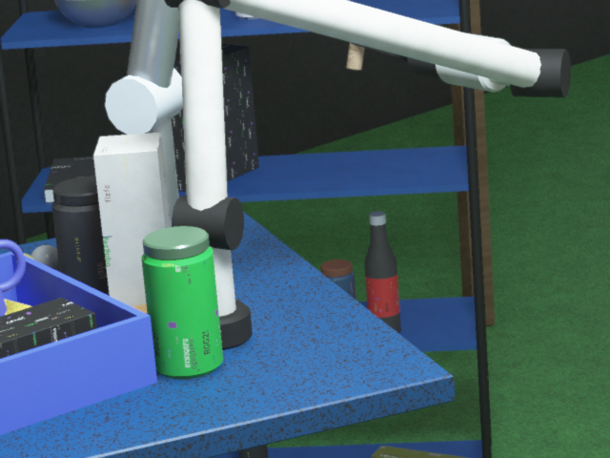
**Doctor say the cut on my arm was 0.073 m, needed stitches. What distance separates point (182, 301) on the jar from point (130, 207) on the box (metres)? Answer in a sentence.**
The distance from point (182, 301) on the jar to point (130, 207) on the box is 0.21 metres.

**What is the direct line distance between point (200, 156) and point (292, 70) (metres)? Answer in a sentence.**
Measured in 3D, the distance from point (200, 156) to point (292, 70) is 3.83 metres.

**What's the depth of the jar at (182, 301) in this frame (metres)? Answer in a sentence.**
Measured from the camera, the jar at (182, 301) is 2.08 metres away.

